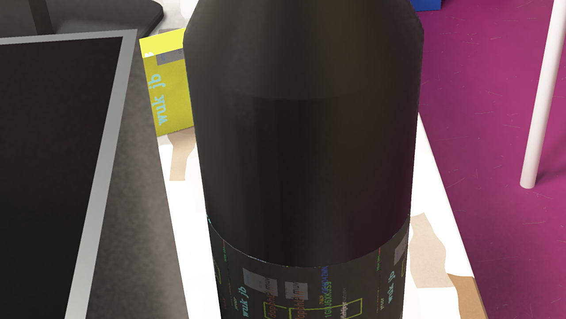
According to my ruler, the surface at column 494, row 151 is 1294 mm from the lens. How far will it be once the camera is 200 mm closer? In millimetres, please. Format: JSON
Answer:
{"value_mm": 1094}
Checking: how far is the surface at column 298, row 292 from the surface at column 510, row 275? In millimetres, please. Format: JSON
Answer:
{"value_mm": 897}
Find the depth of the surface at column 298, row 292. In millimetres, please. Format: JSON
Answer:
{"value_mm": 244}
